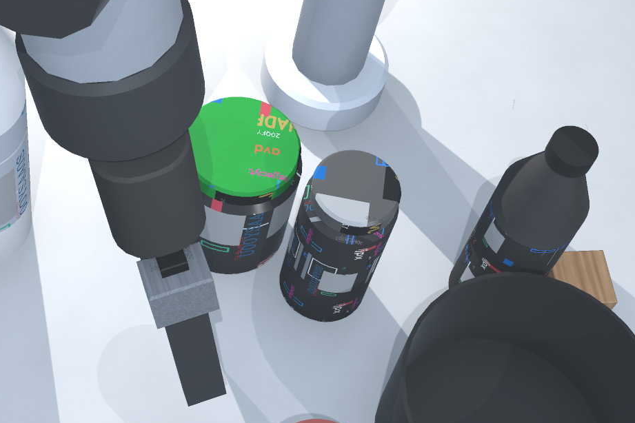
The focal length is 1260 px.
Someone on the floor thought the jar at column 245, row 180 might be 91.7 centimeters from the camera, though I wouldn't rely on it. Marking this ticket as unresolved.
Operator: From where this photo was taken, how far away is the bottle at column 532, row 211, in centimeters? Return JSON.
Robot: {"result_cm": 79.2}
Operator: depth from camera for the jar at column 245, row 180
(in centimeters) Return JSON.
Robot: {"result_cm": 81.4}
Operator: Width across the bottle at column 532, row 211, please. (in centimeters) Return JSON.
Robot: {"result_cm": 5.7}
